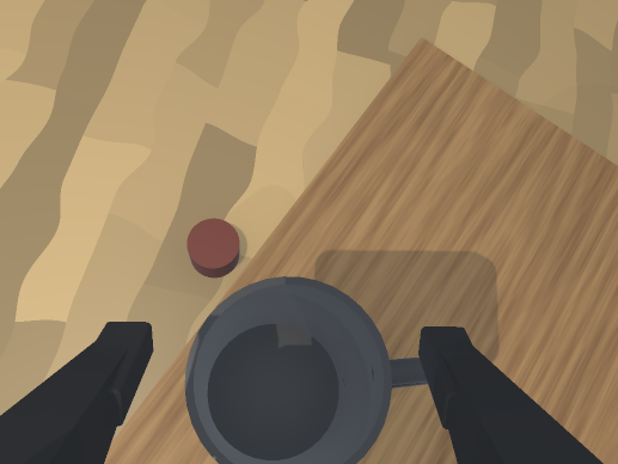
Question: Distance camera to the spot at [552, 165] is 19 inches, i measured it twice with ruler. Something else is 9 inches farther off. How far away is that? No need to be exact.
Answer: 28 inches

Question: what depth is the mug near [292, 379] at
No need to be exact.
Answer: about 16 inches

